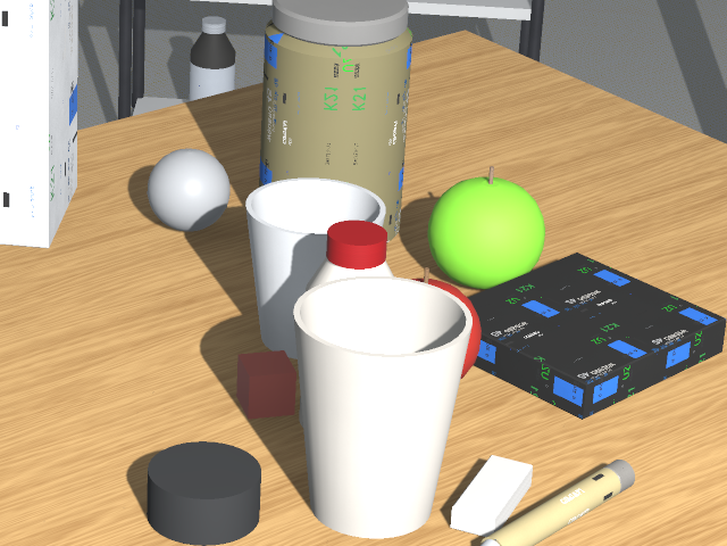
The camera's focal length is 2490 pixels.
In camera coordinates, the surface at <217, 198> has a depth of 145.8 cm.
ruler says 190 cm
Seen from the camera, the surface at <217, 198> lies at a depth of 190 cm.
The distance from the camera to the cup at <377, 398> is 148.3 cm.
